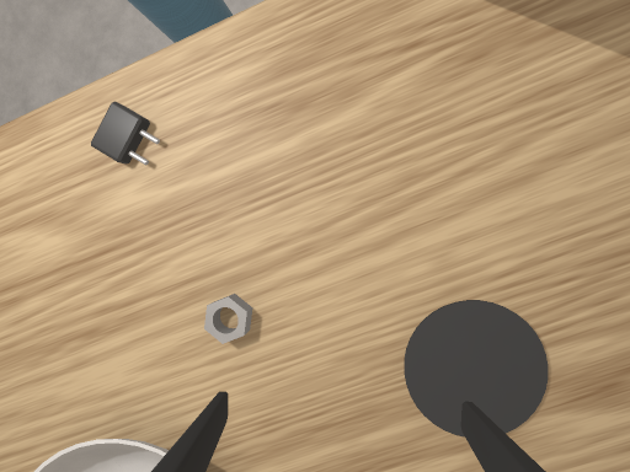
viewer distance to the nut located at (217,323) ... 13.9 in.
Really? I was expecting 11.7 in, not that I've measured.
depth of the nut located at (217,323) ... 13.9 in.
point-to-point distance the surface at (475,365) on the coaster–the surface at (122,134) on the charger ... 12.7 in.
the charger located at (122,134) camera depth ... 13.8 in.
